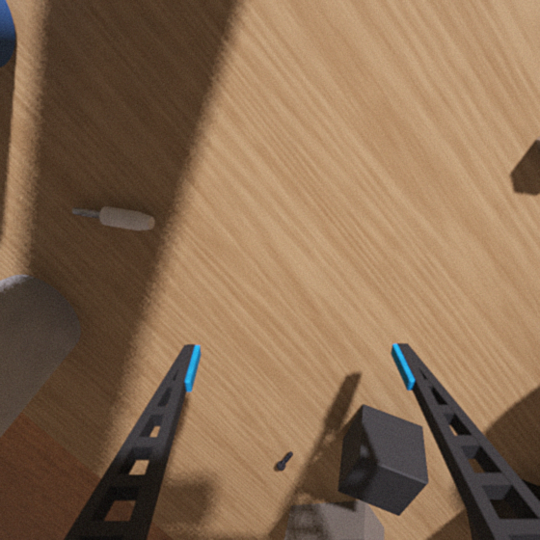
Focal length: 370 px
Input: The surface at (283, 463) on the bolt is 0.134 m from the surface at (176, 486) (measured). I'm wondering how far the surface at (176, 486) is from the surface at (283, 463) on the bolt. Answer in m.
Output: 0.134 m
